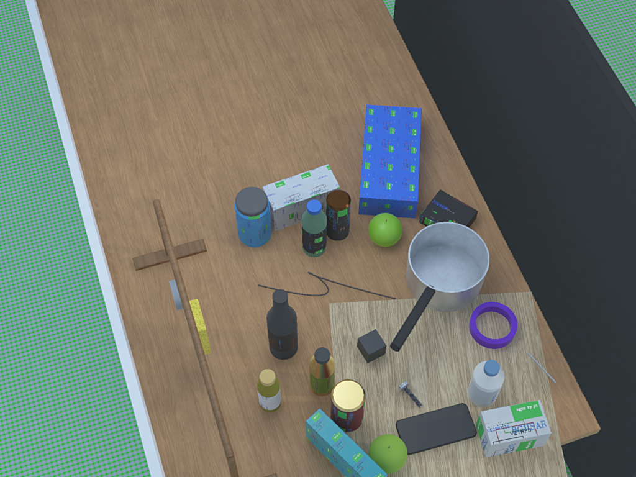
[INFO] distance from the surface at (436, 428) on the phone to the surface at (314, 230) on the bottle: 1.6 feet
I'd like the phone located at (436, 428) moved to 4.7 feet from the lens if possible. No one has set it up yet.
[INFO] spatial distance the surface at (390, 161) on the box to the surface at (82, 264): 4.6 feet
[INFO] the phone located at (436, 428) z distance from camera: 6.6 feet
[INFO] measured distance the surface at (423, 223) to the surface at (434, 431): 1.6 feet
